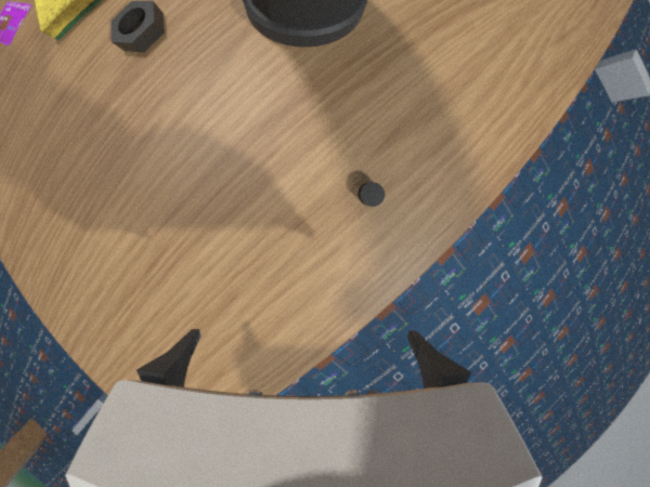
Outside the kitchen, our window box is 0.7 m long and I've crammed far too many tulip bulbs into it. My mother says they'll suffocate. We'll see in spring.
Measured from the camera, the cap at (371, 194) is 0.188 m away.
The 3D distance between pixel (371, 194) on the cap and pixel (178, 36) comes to 0.189 m.
